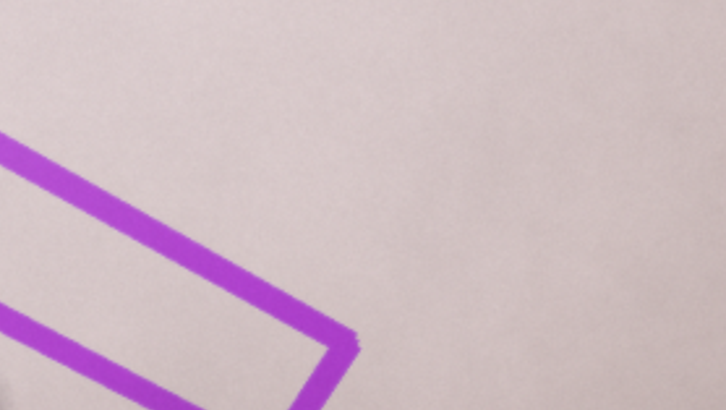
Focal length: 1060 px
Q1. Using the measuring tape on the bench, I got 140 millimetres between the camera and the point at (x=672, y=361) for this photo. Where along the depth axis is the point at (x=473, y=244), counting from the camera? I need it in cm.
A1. 13.6

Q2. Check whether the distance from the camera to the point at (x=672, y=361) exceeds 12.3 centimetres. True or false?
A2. True

